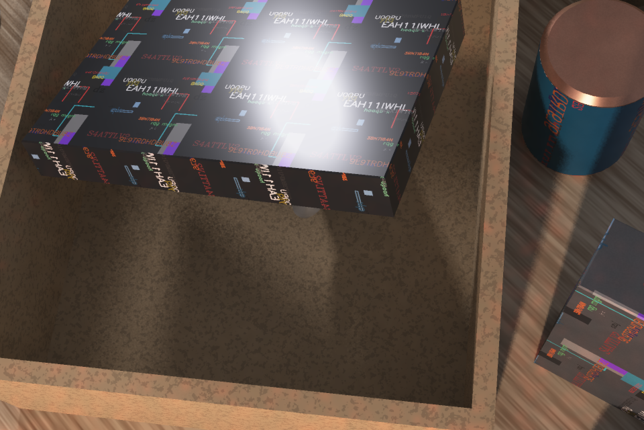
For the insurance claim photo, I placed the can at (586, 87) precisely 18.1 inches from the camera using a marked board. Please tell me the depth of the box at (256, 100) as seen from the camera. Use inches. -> 17.2 inches
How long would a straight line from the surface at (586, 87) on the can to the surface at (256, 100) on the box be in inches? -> 6.4 inches
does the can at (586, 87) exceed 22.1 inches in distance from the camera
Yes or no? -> No
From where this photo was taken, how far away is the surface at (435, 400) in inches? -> 19.8 inches
